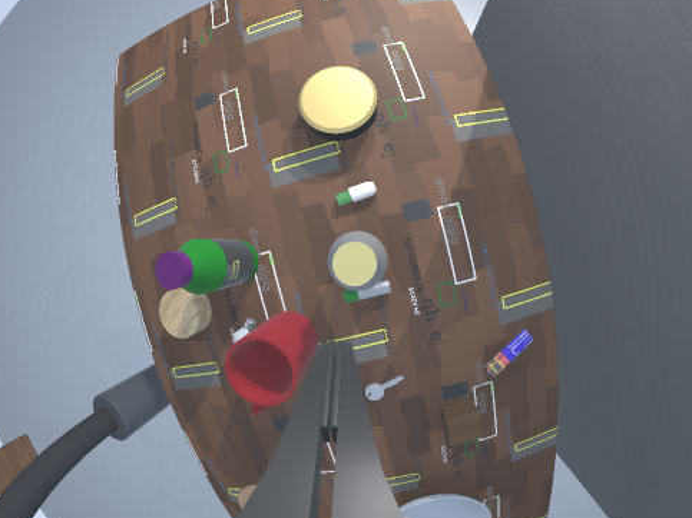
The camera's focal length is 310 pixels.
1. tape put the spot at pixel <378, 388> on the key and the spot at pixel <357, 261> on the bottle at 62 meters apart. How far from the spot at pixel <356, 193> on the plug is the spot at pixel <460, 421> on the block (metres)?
about 0.277 meters
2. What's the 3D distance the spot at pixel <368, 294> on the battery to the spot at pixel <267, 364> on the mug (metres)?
about 0.137 meters
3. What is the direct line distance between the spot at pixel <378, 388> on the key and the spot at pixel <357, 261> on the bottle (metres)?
It looks closer to 0.201 meters, so I'd double-check that 62 meters.
